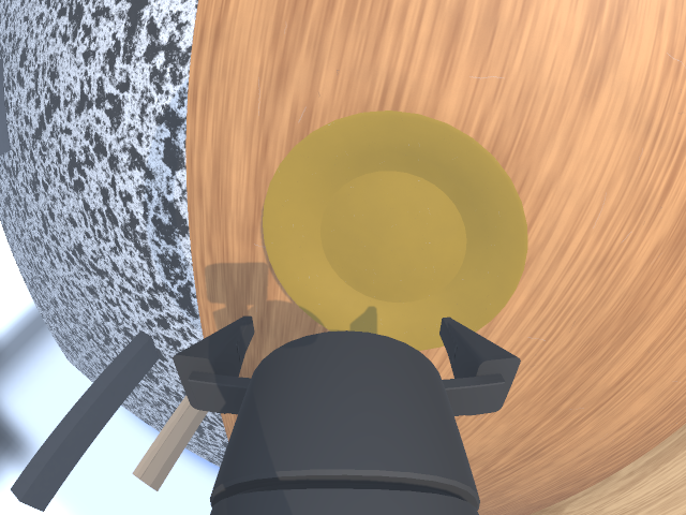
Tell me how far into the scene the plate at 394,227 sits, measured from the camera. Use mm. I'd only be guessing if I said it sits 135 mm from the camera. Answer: Seen from the camera, the plate at 394,227 lies at a depth of 235 mm.
